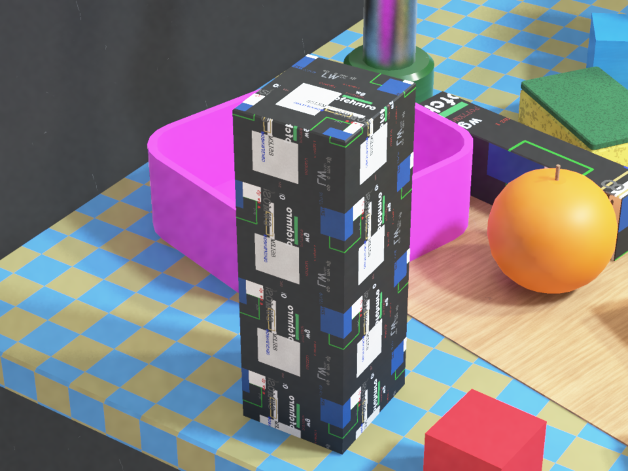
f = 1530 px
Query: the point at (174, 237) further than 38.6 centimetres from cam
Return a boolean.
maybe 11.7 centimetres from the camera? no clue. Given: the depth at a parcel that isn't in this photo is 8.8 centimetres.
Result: True
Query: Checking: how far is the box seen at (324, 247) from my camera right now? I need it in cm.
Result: 78 centimetres
